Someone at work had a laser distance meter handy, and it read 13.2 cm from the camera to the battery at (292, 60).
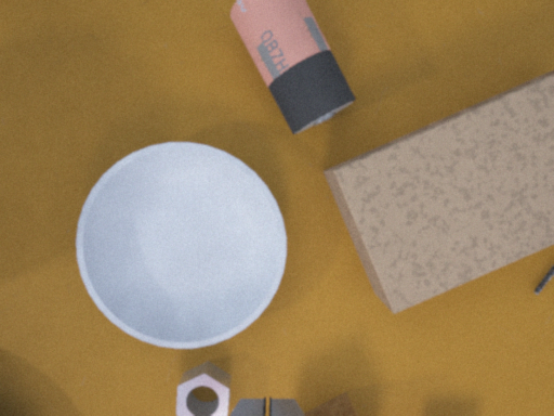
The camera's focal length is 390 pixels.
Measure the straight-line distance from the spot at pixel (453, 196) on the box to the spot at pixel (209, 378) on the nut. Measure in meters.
approximately 0.116 metres
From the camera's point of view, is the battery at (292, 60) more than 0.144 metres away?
no
